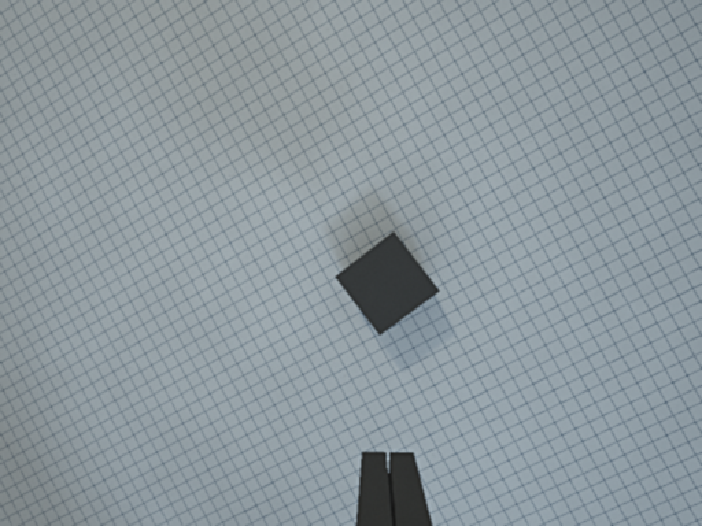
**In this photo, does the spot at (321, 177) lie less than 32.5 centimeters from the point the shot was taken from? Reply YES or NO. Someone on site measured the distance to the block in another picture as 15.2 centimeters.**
YES

